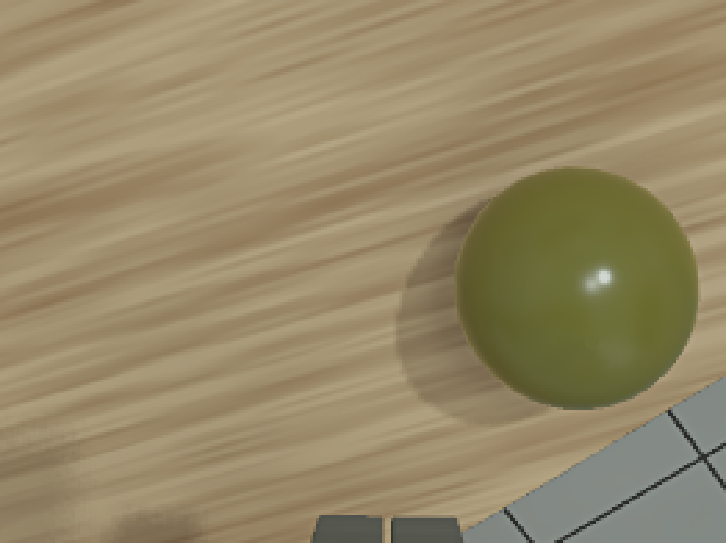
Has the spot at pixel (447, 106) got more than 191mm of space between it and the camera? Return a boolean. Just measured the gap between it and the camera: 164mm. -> false
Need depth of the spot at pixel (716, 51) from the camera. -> The depth is 159mm.
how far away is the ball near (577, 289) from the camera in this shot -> It's 141mm away.
